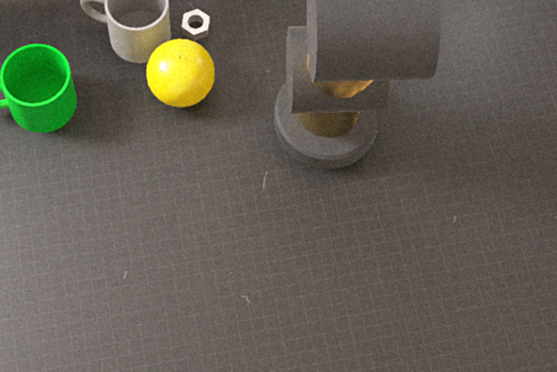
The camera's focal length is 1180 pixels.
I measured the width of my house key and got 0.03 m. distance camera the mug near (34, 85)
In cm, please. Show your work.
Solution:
True size ≈ 9.9 cm
Endpoints: (0, 69), (76, 106)
Size in the image = √((76 − 0)² + (106 − 69)²) = 85 px
Depth = focal length × true size / size in the image = 1180 × 9.9 / 85 = 137.4 cm
